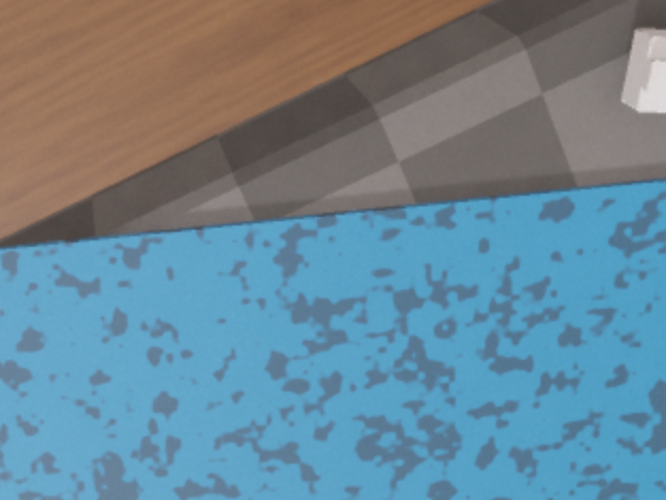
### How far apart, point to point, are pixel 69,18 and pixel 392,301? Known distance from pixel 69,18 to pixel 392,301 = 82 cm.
82 cm

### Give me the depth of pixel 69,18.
That's 100 cm.

